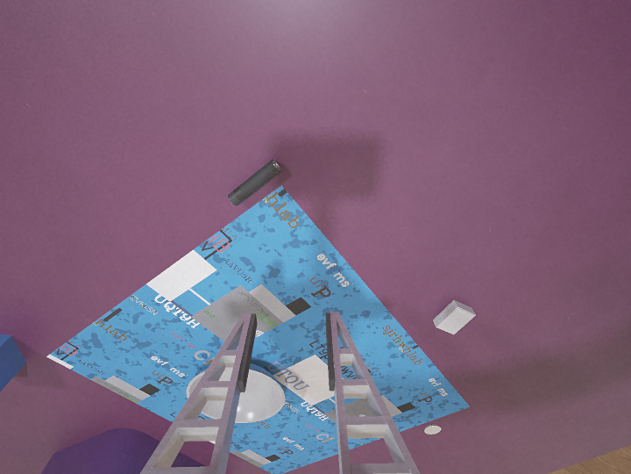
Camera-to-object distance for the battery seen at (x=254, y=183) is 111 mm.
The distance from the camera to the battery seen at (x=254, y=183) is 111 mm.
